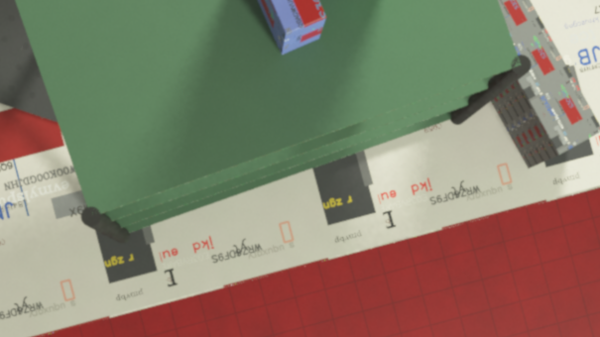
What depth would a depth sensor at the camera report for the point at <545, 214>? 3.79 m
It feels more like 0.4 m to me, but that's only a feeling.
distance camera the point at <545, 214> 3.79 m
